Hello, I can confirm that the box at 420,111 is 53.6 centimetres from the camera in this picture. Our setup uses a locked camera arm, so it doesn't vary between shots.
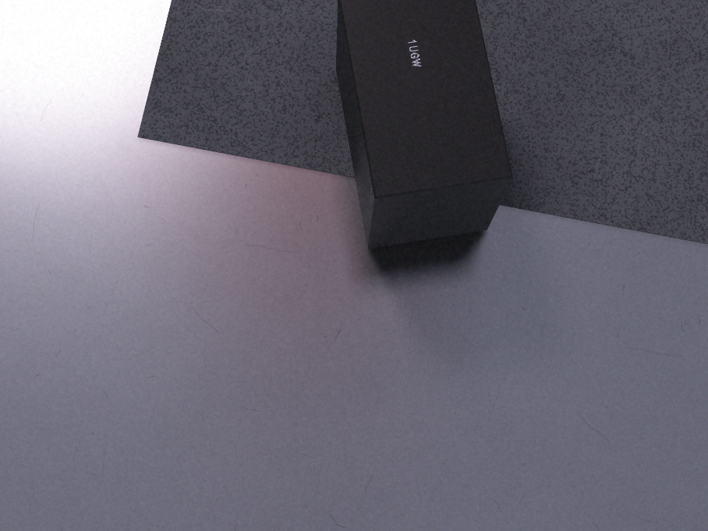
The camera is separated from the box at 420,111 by 53.6 centimetres.
